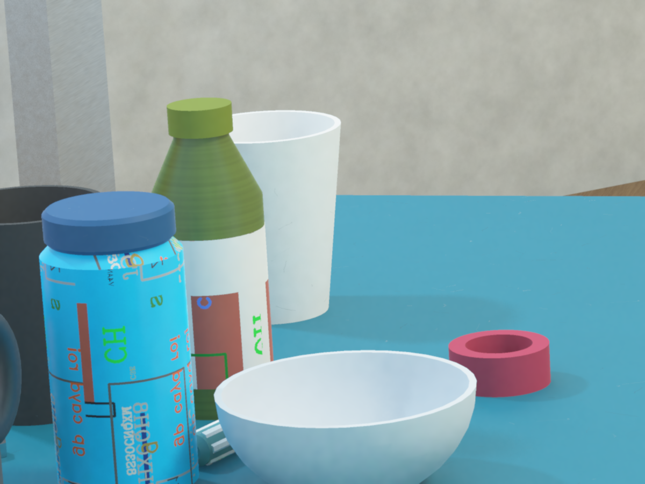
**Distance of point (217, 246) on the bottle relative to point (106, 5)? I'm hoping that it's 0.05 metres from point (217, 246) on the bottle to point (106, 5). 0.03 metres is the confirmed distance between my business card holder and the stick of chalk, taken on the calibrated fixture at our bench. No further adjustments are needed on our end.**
approximately 2.81 metres

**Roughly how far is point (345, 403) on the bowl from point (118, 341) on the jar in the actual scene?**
approximately 0.13 metres

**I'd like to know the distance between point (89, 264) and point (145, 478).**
approximately 0.1 metres

